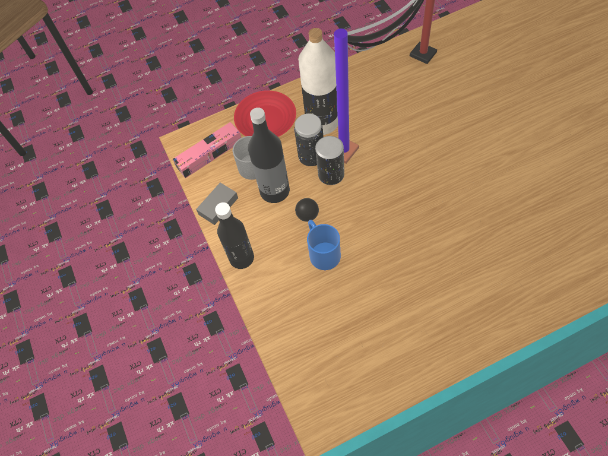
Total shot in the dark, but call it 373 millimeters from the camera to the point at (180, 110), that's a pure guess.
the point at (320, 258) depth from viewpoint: 1334 millimeters.
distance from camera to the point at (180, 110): 2485 millimeters.
